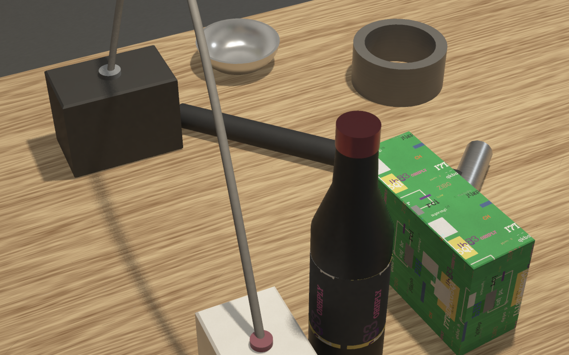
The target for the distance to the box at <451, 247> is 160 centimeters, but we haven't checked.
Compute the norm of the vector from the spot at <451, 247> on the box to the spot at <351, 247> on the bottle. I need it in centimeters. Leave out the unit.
10.1
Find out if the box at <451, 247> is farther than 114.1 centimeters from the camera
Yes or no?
No.
